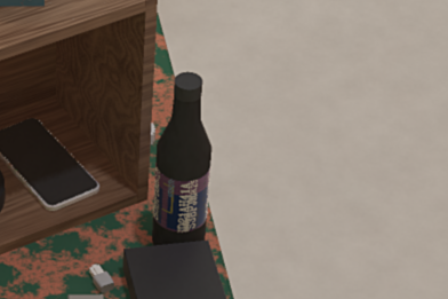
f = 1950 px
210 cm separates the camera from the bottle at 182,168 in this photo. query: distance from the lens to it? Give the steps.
Distance from the camera ≈ 210.0 cm (given)
No estimate is needed, so the answer is 210.0 cm.
